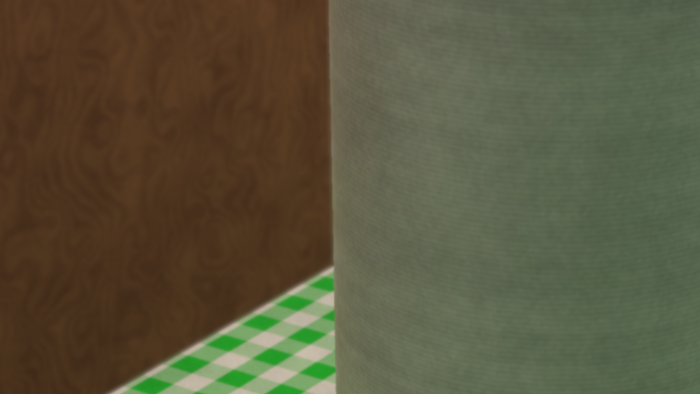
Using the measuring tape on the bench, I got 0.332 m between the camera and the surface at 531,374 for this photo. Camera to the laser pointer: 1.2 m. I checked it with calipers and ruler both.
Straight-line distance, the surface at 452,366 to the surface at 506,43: 0.05 m.
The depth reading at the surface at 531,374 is 0.332 m.
